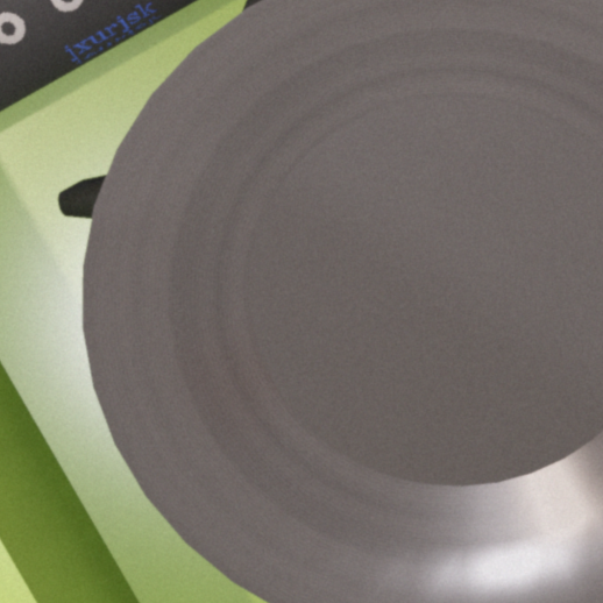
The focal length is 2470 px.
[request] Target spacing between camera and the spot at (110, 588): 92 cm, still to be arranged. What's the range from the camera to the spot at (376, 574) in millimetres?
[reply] 669 mm
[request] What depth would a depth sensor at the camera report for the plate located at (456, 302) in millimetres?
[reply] 651 mm
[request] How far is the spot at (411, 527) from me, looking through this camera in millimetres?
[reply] 670 mm
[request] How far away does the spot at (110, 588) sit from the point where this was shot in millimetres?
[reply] 717 mm
